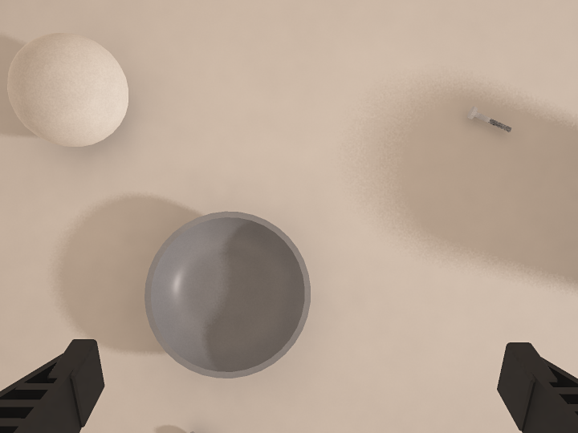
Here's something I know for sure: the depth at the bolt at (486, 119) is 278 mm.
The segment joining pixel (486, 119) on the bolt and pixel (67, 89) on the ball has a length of 221 mm.
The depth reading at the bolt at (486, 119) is 278 mm.
